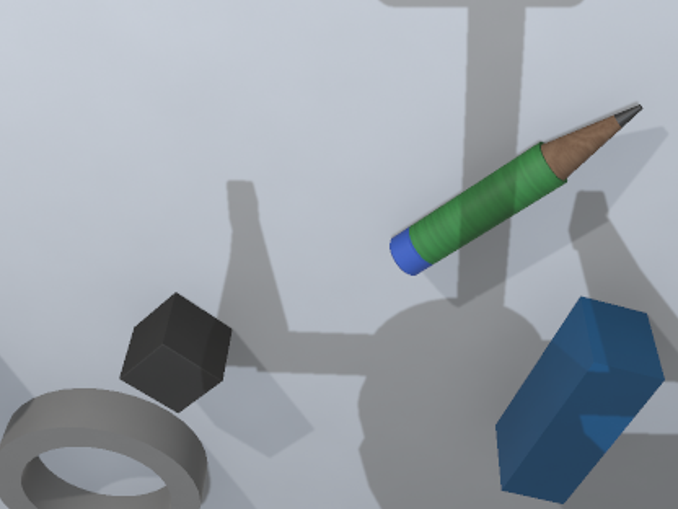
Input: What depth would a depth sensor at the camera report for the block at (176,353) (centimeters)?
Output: about 39.2 cm
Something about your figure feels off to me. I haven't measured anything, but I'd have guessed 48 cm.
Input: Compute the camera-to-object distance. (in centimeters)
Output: about 39.2 cm
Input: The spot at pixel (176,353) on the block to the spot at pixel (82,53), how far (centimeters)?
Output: about 12.8 cm
